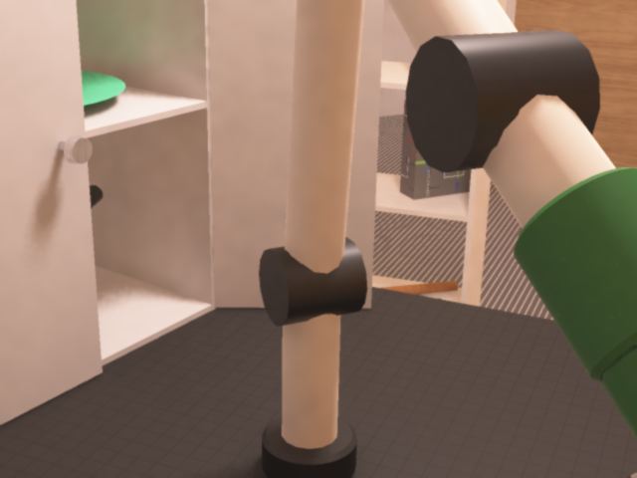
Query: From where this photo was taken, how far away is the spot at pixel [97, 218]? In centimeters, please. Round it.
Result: 120 cm
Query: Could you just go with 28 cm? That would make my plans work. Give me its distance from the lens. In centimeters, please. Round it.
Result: 120 cm
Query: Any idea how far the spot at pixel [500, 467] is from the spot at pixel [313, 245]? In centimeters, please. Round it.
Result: 28 cm
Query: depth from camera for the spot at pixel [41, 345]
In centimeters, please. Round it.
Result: 89 cm
